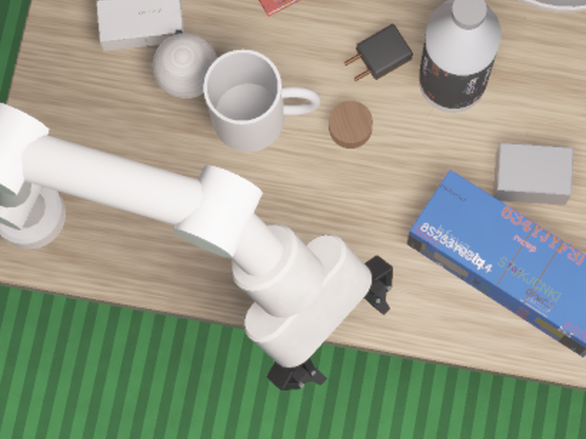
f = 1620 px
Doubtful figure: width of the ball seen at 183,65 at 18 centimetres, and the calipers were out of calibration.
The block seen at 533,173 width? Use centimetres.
7 centimetres
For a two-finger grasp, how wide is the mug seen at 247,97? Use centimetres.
8 centimetres
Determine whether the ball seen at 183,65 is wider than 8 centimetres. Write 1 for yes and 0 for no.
0
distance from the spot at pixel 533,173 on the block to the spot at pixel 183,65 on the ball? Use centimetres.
35 centimetres
